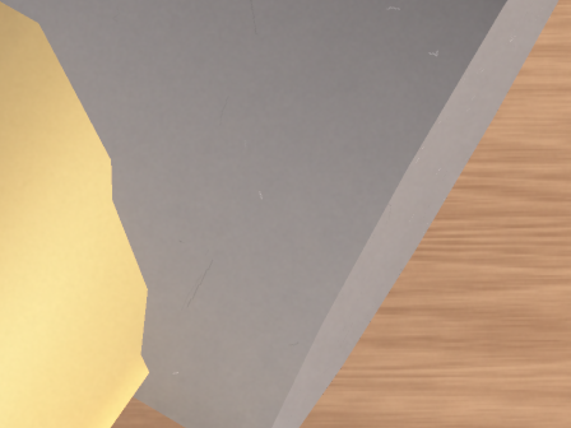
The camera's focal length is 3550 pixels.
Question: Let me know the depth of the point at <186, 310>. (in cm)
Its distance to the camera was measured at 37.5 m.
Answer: 37.5 m can't be right. It looks like about 37.5 centimetres.

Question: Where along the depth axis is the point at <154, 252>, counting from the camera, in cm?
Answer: 37.2 centimetres.

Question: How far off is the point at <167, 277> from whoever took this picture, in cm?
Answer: 37.3 centimetres.

